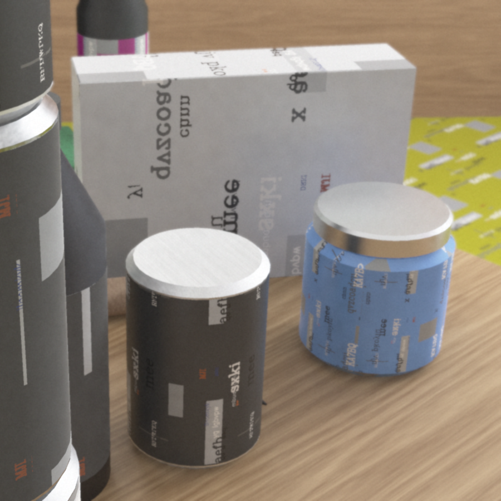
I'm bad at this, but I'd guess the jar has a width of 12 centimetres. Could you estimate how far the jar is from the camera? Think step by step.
True span ≈ 8.6 cm
Edge pixels: (303, 271), (449, 287)
Span in pixels = √((449 − 303)² + (287 − 271)²) = 147 px
Focal length ≈ 1090 px
Depth = focal length × true span / span in pixels = 1090 × 8.6 / 147 = 63.8 cm
